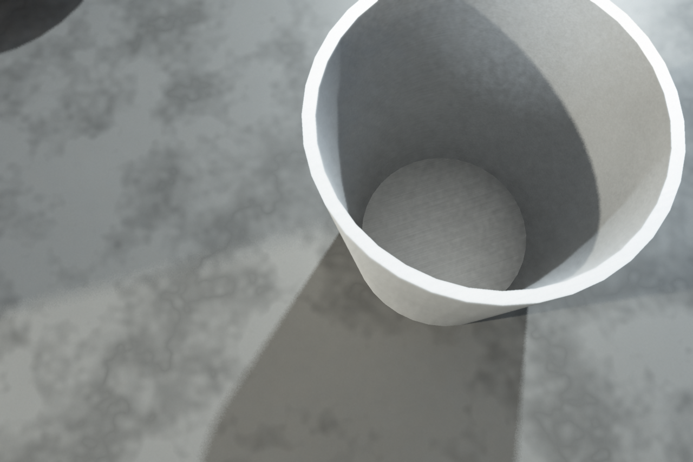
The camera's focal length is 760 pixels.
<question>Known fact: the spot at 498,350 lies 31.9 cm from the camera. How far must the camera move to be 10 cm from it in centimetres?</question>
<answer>21.9 cm.</answer>
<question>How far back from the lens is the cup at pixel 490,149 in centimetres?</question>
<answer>Roughly 32.5 cm.</answer>
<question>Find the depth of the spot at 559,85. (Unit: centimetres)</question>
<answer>Roughly 27.2 cm.</answer>
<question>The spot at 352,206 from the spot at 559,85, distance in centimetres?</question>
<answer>Roughly 8.9 cm.</answer>
